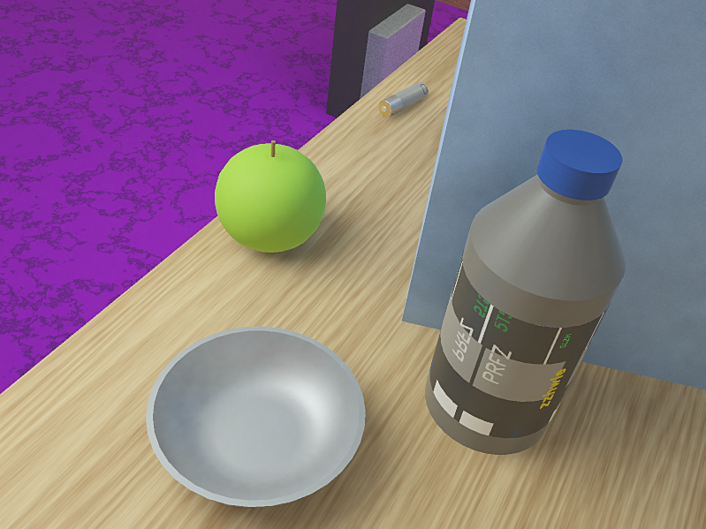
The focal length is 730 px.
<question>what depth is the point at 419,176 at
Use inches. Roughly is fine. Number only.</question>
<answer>21</answer>
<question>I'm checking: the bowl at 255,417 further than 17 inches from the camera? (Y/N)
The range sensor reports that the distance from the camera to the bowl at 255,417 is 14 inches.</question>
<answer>N</answer>
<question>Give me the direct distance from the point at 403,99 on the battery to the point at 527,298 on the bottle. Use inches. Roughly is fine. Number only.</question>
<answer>13</answer>
